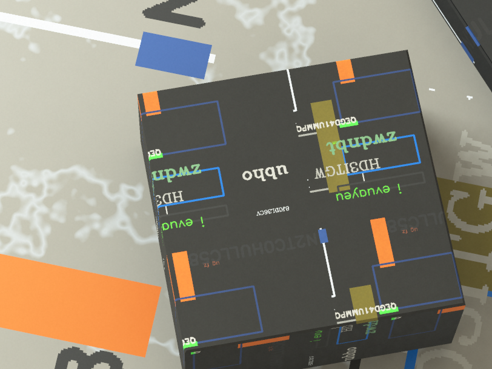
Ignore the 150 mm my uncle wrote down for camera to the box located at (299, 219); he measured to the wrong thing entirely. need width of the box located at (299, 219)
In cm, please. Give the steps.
Distance ~ 79.4 cm
Opposite edges: (159, 242), (440, 193)
Size in pixels = sqrt((440 - 159)**2 + (242 - 193)**2) = 285 px
Focal length ~ 2240 px
True size = distance * size in pixels / focal length = 79.4 * 285 / 2240 = 10.1 cm
